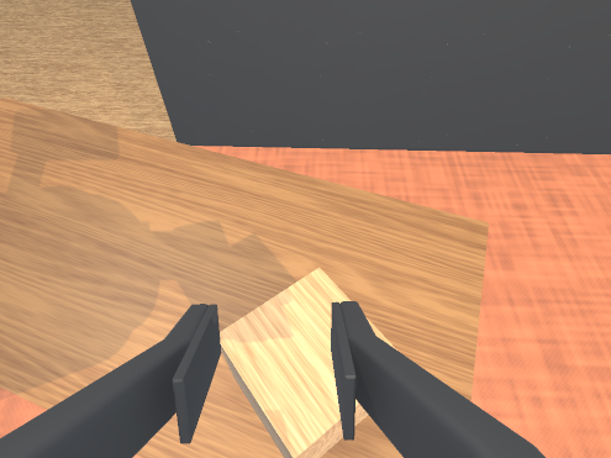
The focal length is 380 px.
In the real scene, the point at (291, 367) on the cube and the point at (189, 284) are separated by 10.9 cm, point to point.
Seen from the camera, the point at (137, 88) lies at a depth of 211 cm.
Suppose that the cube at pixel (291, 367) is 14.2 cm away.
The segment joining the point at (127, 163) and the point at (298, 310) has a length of 21.3 cm.
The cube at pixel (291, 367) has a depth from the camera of 14.2 cm.
